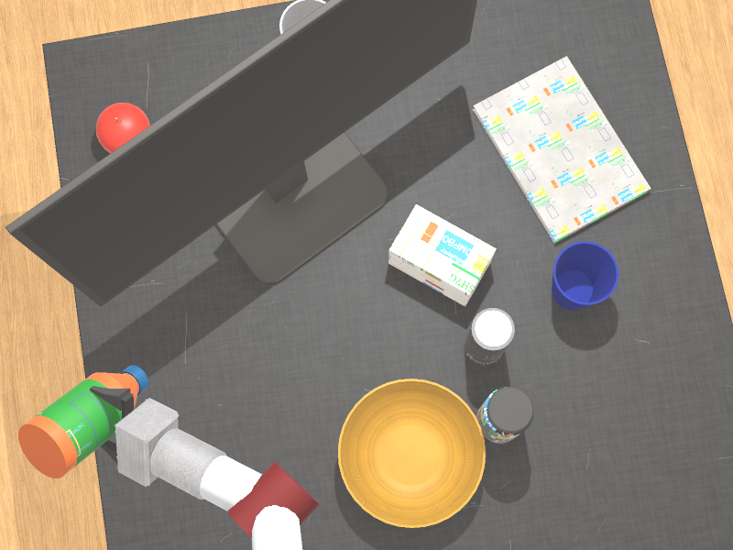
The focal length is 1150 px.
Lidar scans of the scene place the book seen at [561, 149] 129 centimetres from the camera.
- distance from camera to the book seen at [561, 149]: 129 centimetres
